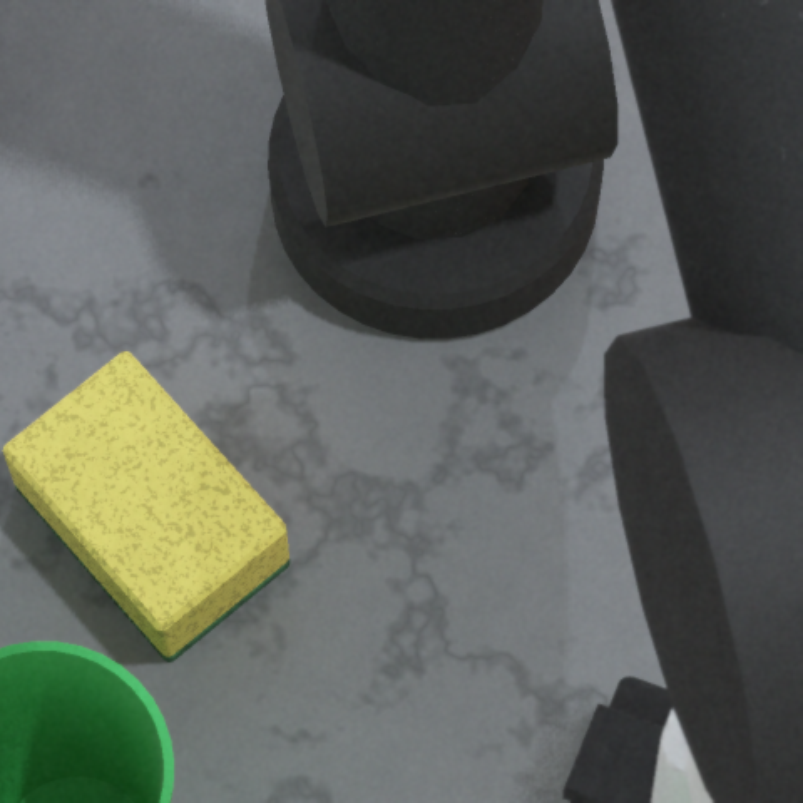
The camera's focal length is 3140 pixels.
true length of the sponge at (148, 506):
92 mm
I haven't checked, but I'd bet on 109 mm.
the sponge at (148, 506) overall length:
92 mm
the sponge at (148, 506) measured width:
60 mm
